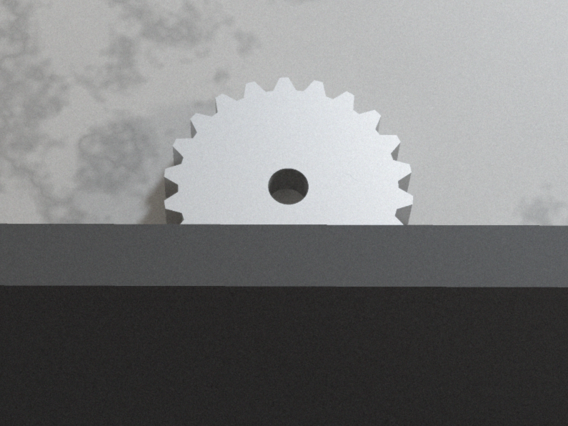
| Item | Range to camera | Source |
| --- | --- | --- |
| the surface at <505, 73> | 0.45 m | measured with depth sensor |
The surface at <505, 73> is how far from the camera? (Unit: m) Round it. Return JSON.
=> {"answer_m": 0.45}
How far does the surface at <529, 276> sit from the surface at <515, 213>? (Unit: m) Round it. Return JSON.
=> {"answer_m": 0.16}
